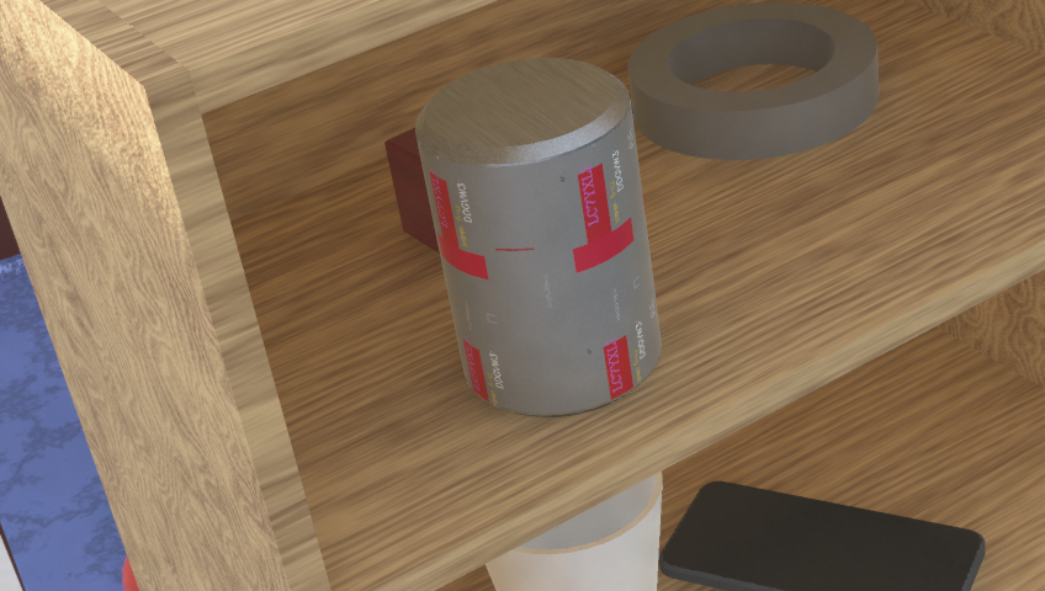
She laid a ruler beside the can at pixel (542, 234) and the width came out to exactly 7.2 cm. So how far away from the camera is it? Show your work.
Actual size: about 7.2 cm (your figure)
Edge pixels: (441, 258), (644, 217)
Apparent size = sqrt((644 - 441)^2 + (258 - 217)^2) = 207 px
Focal length: about 1750 px
Depth = focal length * actual size / apparent size = 1750 * 7.2 / 207 = 60.9 cm
